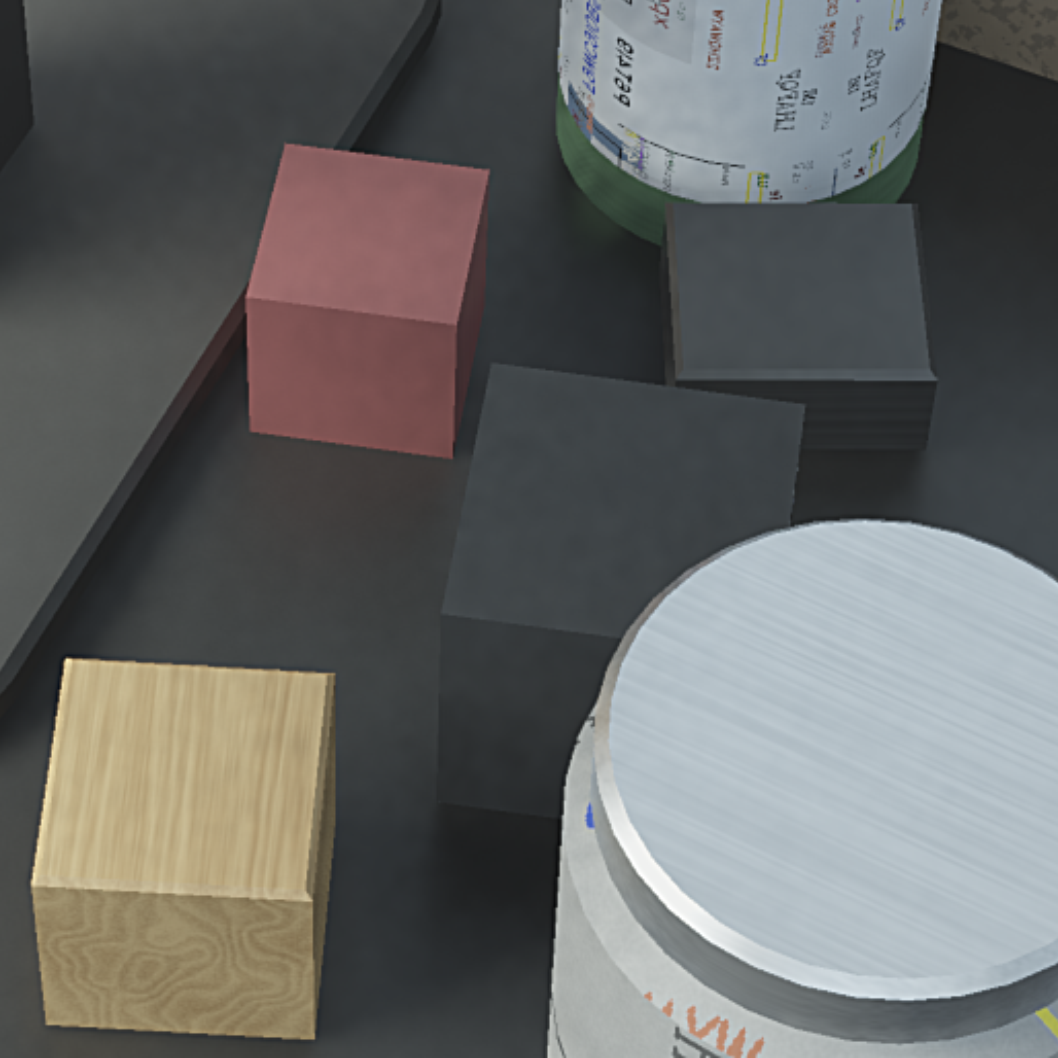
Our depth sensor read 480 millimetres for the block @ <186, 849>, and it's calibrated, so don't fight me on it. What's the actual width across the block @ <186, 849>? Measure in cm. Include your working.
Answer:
Depth ≈ 48.0 cm (your figure)
Edge pixels: (40, 840), (330, 857)
Size in the image = √((330 − 40)² + (857 − 840)²) = 290 px
Focal length ≈ 4200 px
Real size = depth × size in the image ÷ focal length = 48.0 × 290 ÷ 4200 = 3.3 cm
